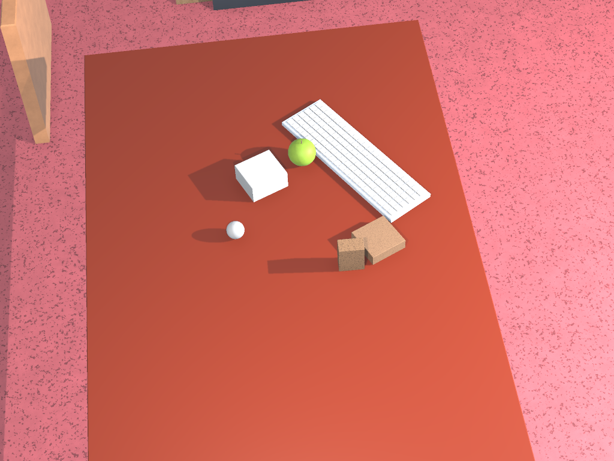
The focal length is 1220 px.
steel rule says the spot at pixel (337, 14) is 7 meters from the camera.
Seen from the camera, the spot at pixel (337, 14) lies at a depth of 7 meters.
